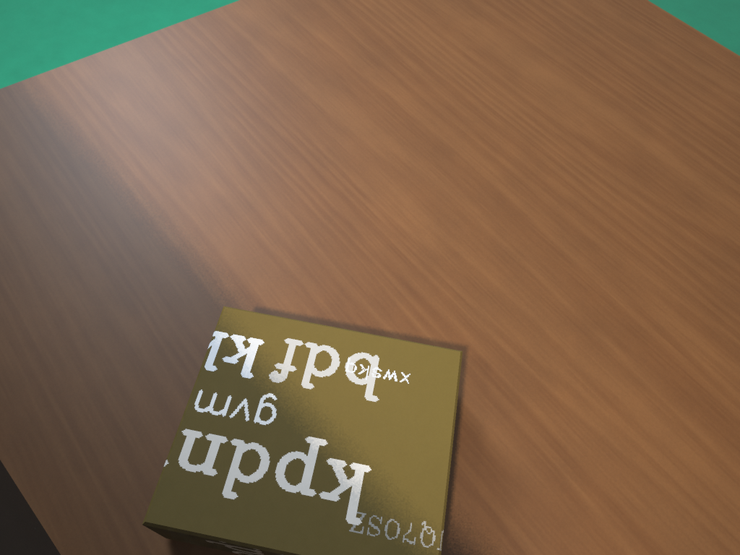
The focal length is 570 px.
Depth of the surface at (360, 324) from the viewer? 222 mm
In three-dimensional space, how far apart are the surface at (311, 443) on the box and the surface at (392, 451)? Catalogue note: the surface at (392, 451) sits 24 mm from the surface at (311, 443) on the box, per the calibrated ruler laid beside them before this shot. 24 mm
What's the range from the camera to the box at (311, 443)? 167 mm
